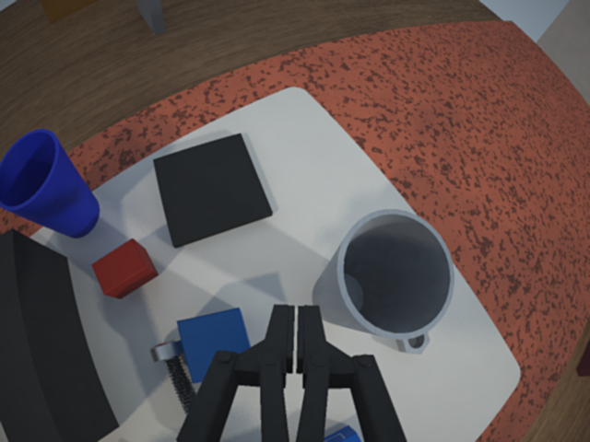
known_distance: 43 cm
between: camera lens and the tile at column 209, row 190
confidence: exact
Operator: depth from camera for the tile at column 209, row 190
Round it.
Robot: 43 cm
